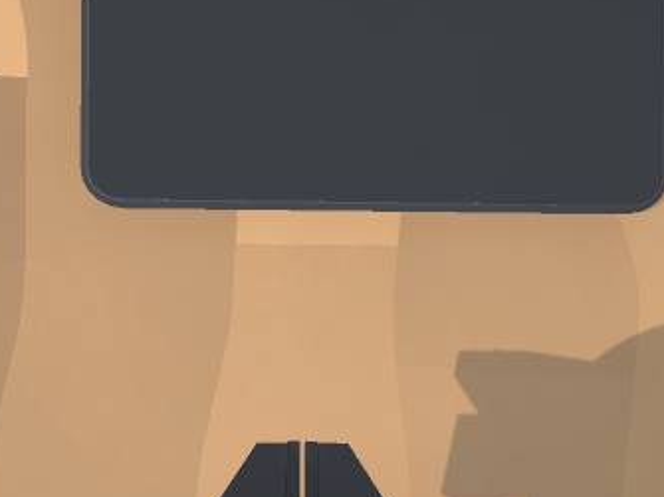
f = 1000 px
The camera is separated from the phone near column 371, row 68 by 24 centimetres.
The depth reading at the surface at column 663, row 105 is 24.8 centimetres.
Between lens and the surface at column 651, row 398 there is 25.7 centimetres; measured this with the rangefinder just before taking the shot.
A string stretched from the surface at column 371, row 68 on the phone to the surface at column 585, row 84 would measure 5.3 centimetres.
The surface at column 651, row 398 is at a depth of 25.7 centimetres.
